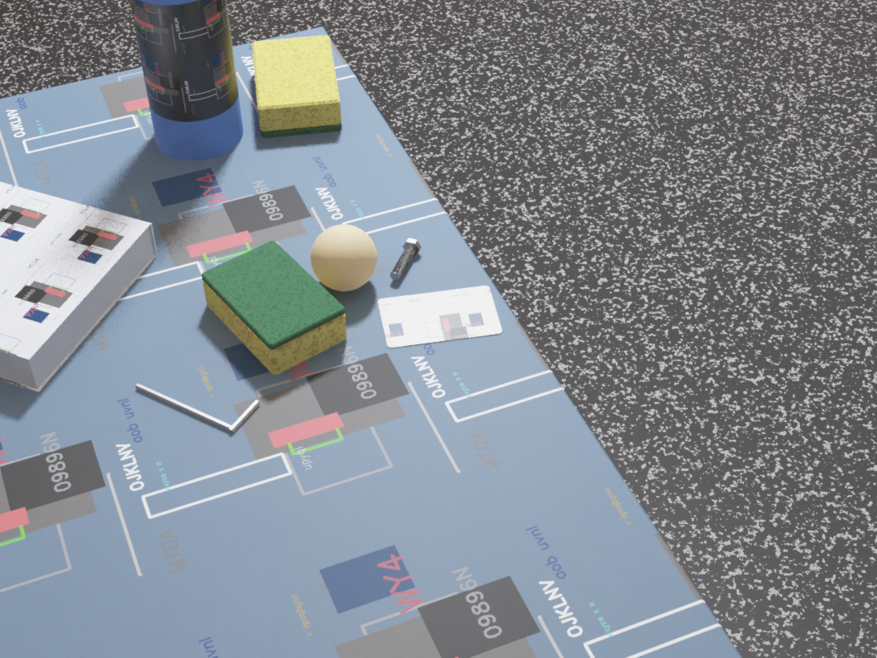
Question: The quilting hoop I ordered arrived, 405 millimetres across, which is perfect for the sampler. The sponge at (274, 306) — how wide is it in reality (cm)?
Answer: About 7 cm

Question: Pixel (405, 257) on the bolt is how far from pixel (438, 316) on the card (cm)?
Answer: About 6.4 cm

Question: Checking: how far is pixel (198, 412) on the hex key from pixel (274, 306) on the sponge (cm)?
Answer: About 9.6 cm

